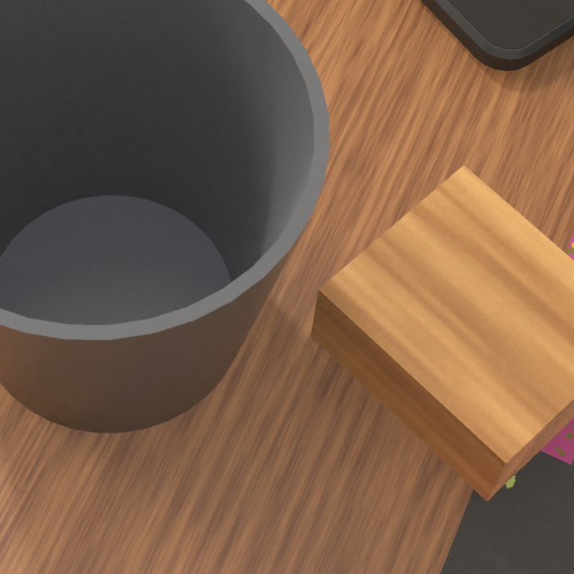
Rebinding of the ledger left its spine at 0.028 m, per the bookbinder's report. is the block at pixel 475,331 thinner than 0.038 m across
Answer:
No.
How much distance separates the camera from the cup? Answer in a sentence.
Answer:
The depth of the cup is 0.386 m.
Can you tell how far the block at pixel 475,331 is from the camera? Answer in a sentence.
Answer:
Measured from the camera, the block at pixel 475,331 is 0.355 m away.
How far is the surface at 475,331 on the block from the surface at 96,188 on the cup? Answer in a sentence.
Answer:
In the real scene, the surface at 475,331 on the block and the surface at 96,188 on the cup are separated by 0.098 m, point to point.
